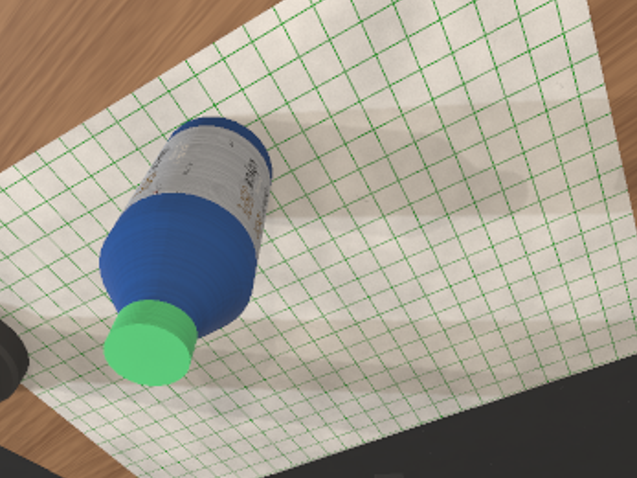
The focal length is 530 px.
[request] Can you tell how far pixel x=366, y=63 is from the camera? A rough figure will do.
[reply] 29 centimetres.
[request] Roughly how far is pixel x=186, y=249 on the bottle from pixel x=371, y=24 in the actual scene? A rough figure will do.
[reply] 15 centimetres.
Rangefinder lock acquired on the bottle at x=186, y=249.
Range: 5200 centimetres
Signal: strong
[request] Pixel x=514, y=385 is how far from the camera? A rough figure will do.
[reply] 41 centimetres.
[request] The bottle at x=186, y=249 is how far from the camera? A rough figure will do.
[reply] About 20 centimetres, going by the photo. Is 5200 centimetres a typo?
